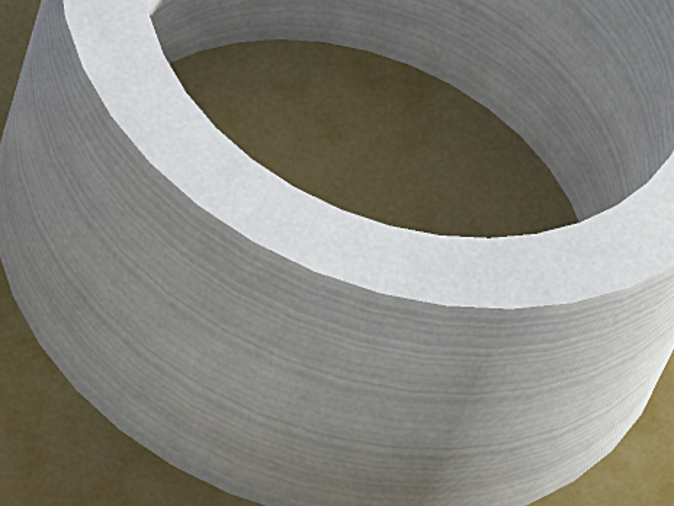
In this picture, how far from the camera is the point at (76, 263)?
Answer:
58.6 centimetres.
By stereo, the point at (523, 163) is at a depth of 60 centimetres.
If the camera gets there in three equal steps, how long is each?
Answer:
20 centimetres.
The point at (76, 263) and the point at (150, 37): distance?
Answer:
3.1 centimetres.
